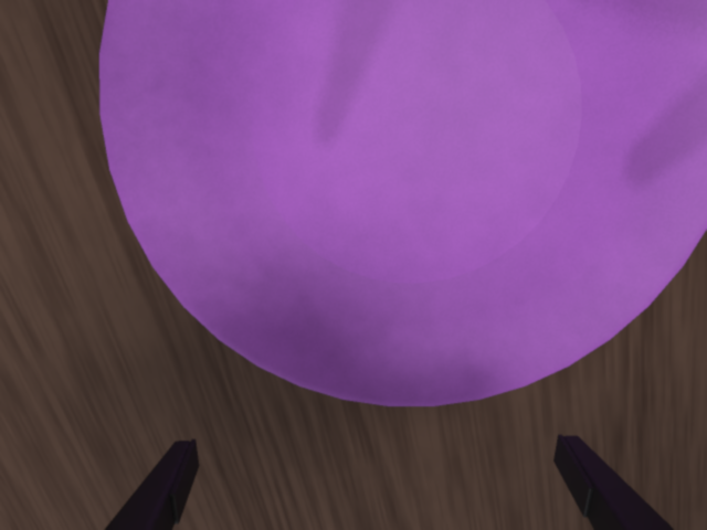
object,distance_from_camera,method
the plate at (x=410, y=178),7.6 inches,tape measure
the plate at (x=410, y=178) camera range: 7.6 inches
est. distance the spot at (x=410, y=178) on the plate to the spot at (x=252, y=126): 2.4 inches
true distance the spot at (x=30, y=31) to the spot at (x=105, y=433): 6.7 inches
